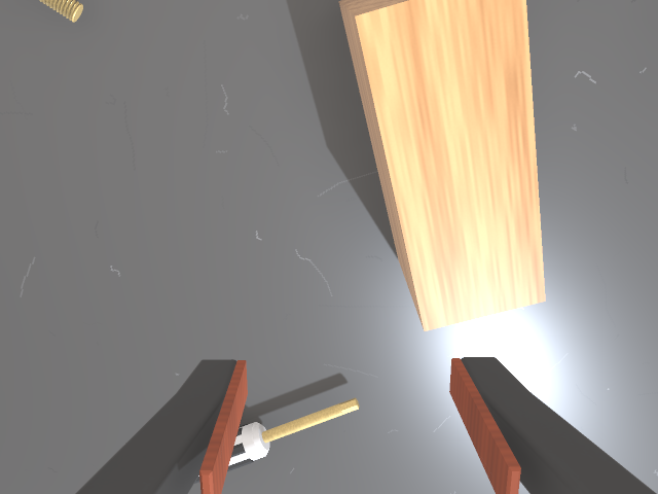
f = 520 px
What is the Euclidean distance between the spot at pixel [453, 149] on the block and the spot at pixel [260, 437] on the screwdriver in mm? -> 213 mm
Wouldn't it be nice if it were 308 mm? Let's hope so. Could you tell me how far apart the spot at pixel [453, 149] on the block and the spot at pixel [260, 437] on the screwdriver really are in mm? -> 213 mm
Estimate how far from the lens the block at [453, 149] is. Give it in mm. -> 181 mm
